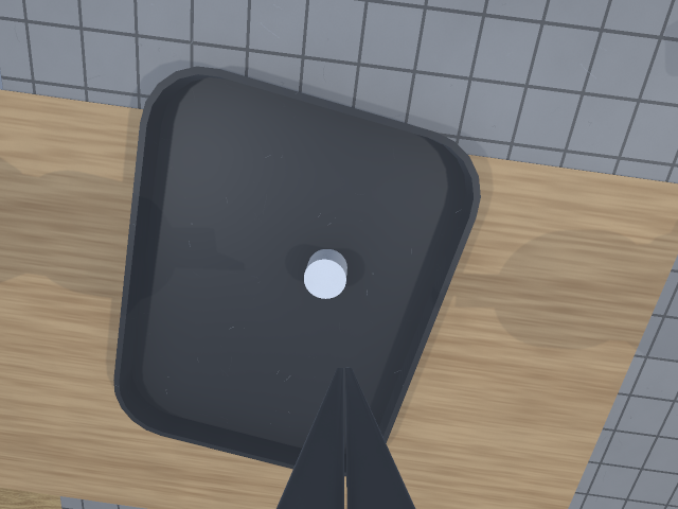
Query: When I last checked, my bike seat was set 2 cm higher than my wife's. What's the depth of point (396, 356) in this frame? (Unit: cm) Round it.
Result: 30 cm
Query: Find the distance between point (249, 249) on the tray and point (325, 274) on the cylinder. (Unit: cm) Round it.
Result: 6 cm
